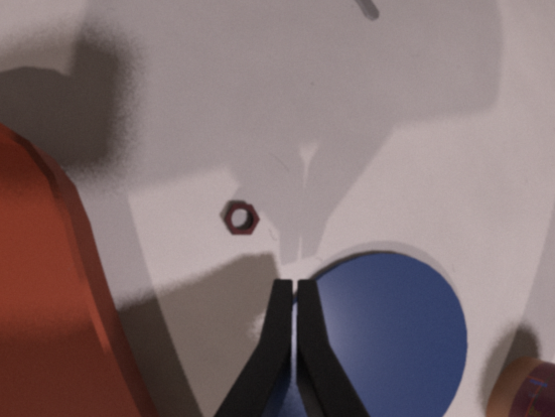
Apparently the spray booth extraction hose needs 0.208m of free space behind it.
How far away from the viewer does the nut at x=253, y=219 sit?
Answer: Approximately 0.113m
